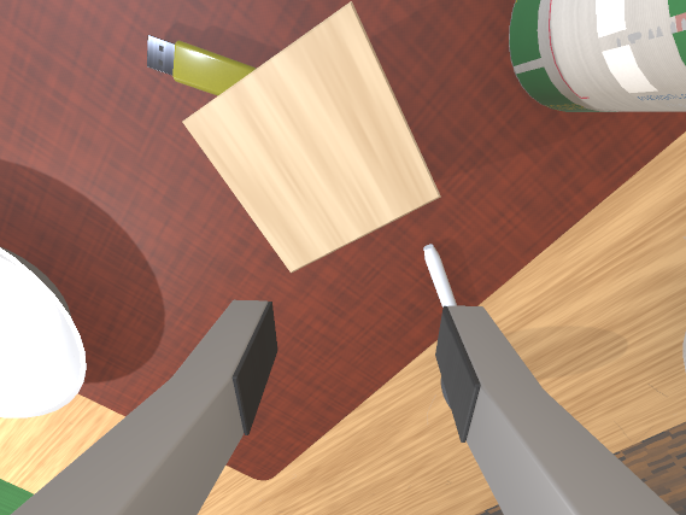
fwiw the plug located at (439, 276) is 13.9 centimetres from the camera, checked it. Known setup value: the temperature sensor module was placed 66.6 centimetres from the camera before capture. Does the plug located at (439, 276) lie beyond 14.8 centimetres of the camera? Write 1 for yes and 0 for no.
0
